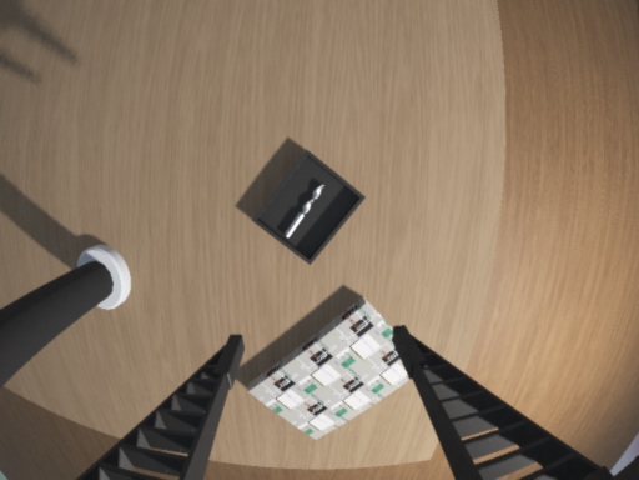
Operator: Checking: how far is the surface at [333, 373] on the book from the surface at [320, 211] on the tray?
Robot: Straight line: 21 cm.
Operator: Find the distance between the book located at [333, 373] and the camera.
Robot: Roughly 37 cm.
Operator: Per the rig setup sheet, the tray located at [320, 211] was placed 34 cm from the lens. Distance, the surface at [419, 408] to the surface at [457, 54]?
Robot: 52.1 cm
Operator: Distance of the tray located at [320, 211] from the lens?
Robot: The depth is 34 cm.
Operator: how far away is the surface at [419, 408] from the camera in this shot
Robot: The depth is 41.5 cm.
